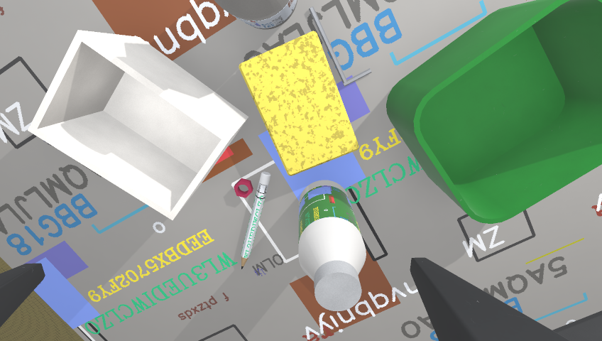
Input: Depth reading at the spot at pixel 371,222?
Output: about 34.7 cm
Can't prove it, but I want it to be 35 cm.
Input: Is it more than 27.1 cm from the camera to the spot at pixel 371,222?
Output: yes
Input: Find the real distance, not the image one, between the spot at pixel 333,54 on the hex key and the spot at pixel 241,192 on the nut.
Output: about 15.6 cm
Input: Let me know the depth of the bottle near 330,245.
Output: about 23.1 cm
